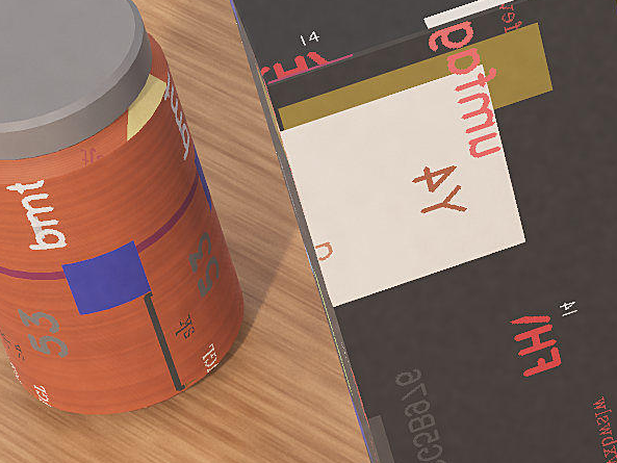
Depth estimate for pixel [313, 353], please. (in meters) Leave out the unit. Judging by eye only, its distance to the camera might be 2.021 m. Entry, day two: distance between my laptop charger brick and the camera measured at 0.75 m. 1.095
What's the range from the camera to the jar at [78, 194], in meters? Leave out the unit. 1.024
